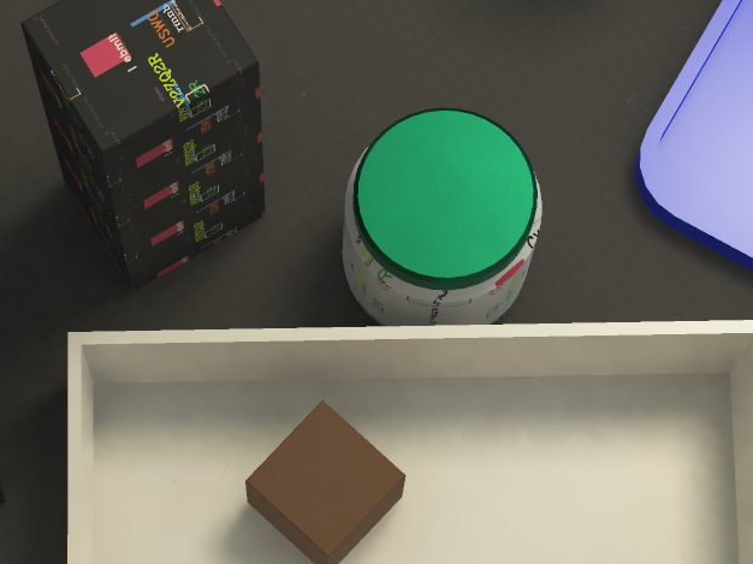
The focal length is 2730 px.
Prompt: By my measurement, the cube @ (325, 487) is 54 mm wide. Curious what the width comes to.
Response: 54 mm.

